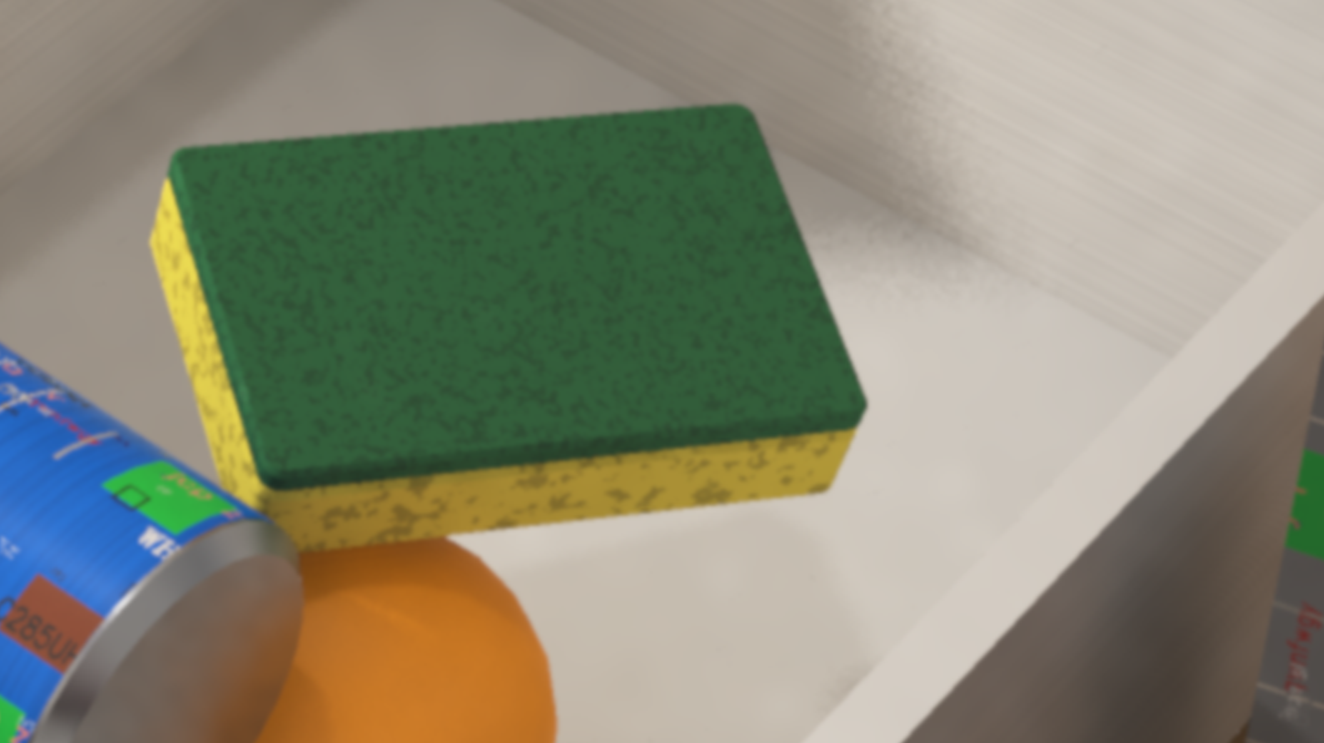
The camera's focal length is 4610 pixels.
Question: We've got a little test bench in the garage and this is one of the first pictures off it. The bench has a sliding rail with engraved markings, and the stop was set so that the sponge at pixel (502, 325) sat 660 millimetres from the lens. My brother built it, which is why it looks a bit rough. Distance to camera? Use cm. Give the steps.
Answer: Depth ≈ 66.0 cm, as given
So the depth is 66.0 cm.
